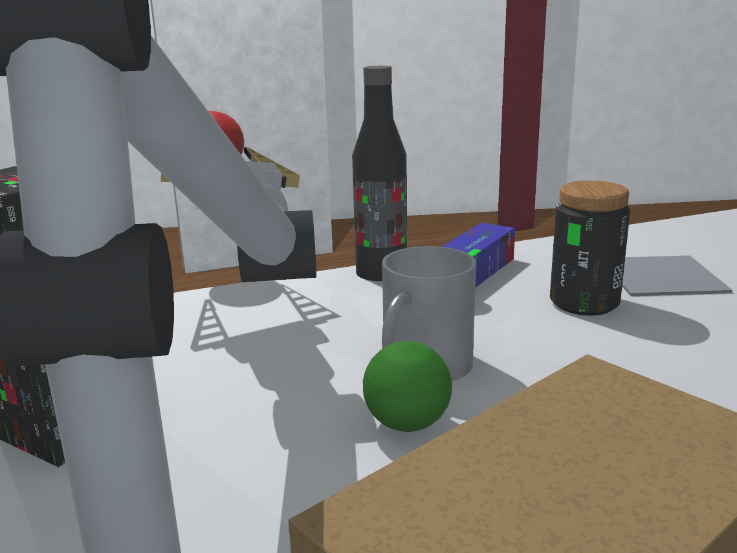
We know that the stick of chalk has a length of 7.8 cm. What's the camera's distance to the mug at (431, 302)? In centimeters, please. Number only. 59.8
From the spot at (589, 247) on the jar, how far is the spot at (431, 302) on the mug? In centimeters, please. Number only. 20.3
